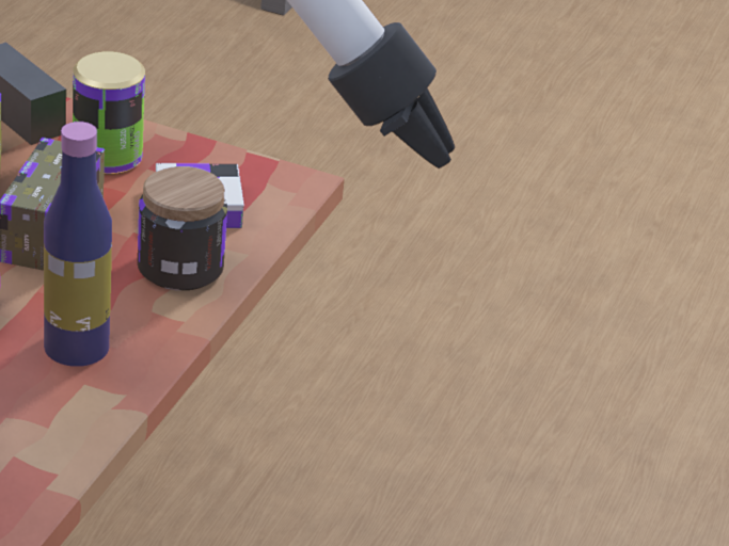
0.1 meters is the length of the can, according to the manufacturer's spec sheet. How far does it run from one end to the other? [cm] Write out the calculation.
Physical size = 10.0 cm, as given
So the length is 10.0 cm.
